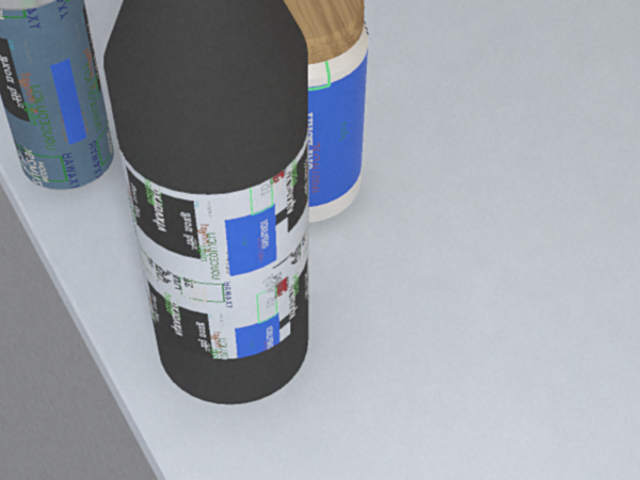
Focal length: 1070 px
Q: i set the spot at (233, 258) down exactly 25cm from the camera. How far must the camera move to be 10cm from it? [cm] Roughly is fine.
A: 15
